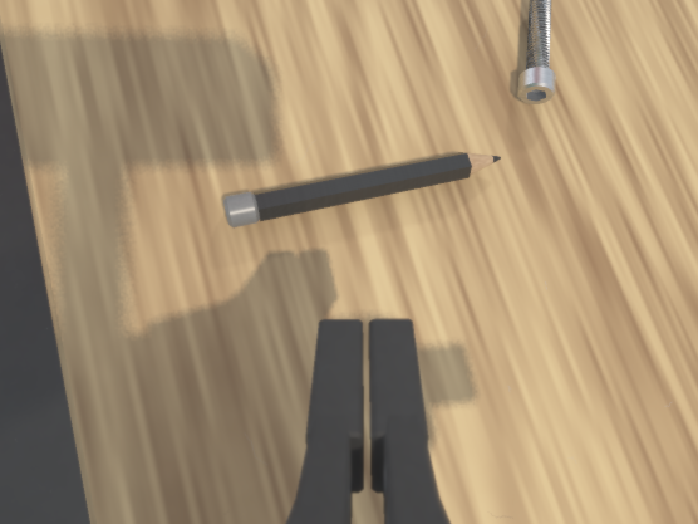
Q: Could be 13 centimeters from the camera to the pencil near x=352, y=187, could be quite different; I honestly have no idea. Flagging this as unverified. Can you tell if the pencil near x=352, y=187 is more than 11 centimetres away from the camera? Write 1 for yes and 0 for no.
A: 1
